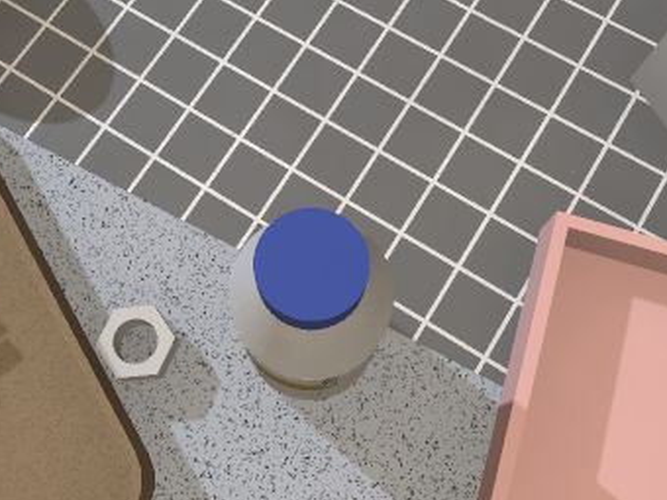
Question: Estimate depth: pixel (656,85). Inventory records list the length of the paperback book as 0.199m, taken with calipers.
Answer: about 0.339m

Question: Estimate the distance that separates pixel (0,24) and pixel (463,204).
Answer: about 0.214m

